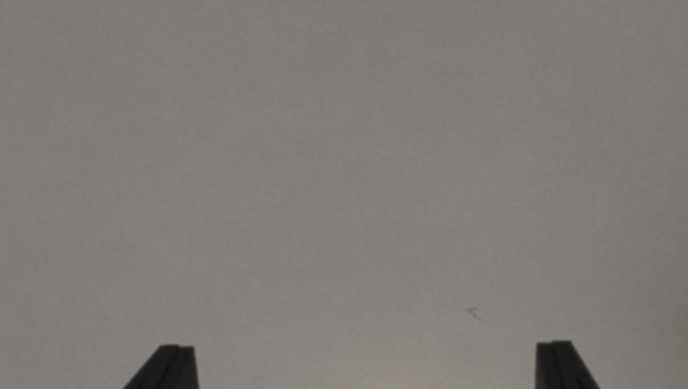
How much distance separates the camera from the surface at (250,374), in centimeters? 22.8 cm
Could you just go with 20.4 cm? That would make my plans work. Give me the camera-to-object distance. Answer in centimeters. 22.8 cm
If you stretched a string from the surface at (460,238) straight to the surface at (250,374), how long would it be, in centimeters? 6.8 cm
